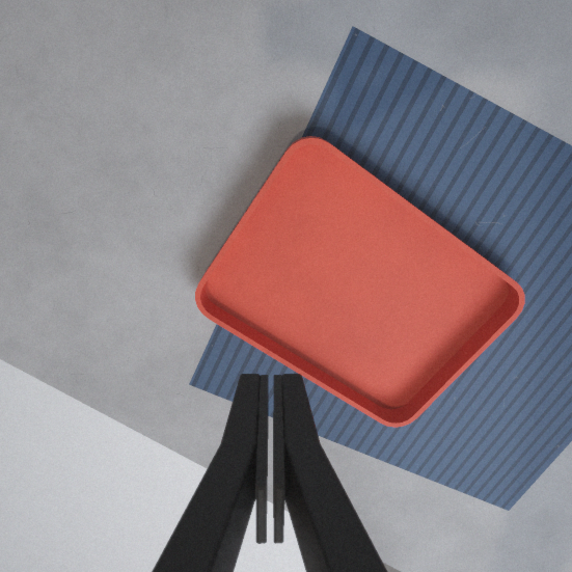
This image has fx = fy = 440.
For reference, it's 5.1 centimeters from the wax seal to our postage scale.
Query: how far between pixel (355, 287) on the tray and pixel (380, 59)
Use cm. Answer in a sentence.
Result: I'd say 13.5 centimeters.
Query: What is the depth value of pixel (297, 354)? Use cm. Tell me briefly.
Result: 31 centimeters, roughly.
